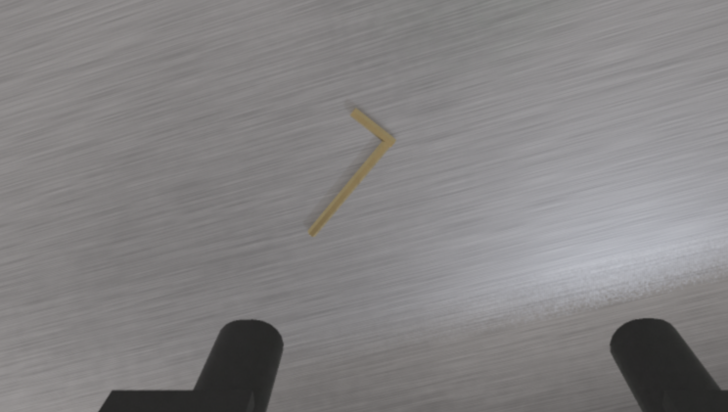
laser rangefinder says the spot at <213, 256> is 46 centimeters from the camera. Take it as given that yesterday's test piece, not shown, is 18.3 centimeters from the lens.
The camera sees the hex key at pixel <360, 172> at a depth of 42.5 centimeters.
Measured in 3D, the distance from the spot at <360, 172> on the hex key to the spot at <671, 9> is 21 centimeters.
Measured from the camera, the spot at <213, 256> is 46 centimeters away.
